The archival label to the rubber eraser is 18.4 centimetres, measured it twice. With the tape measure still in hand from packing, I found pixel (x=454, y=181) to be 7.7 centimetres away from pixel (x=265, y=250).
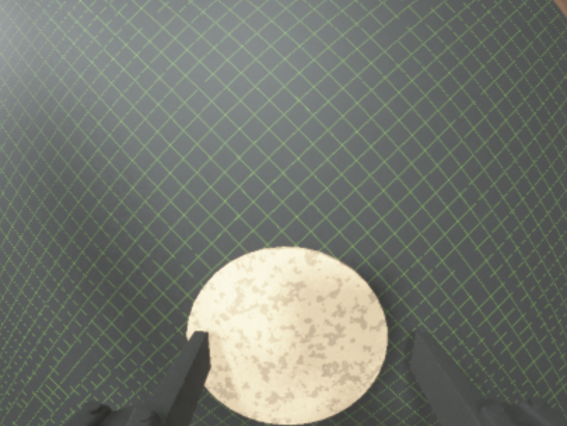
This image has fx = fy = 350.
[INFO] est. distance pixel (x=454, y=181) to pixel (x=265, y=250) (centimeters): 7.7
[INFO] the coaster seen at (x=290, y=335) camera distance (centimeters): 13.1
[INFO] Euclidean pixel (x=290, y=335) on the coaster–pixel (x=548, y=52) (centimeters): 16.7
